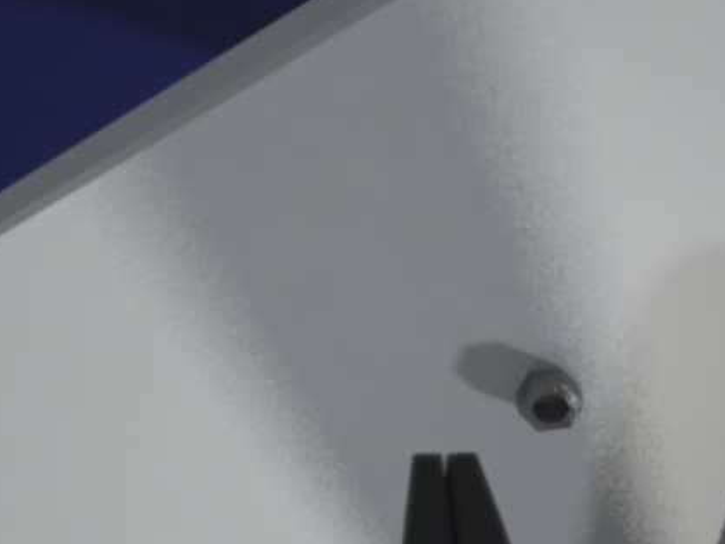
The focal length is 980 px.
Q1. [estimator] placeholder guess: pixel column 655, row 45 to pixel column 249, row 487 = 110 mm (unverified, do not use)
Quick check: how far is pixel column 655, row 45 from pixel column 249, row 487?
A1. approx. 144 mm

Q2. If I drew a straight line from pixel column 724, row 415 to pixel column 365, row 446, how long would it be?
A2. approx. 85 mm

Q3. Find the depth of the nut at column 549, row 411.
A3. approx. 227 mm

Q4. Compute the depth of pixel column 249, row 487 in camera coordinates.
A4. approx. 249 mm

